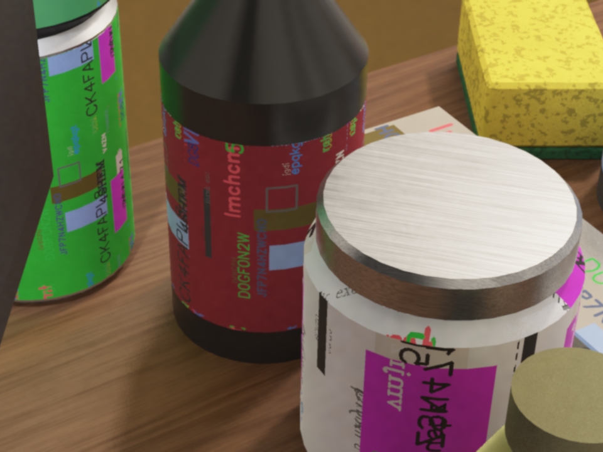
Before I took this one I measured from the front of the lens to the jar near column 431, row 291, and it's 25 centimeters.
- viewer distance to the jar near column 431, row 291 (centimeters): 25
